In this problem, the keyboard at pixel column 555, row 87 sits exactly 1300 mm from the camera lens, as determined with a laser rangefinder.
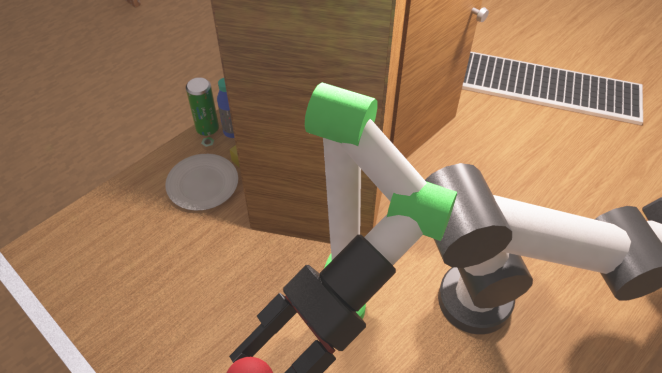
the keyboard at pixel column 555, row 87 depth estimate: 1300 mm.
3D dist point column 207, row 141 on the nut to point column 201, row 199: 141 mm.
